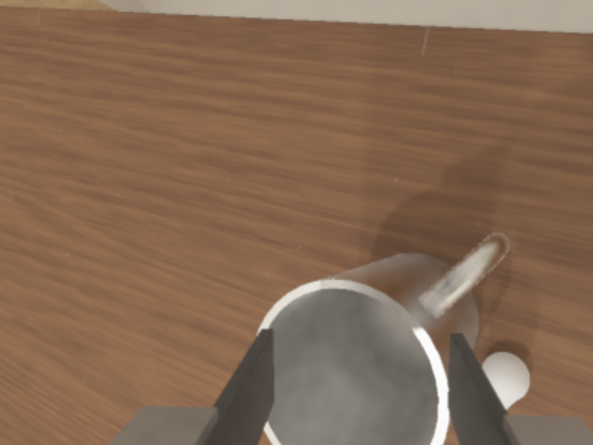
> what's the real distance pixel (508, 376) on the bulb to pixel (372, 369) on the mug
about 7.4 centimeters
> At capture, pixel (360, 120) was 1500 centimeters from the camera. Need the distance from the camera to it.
I think there's been a mix-up: it looks like 24.6 centimeters, not 1500 centimeters.
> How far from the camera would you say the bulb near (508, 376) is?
about 18.3 centimeters
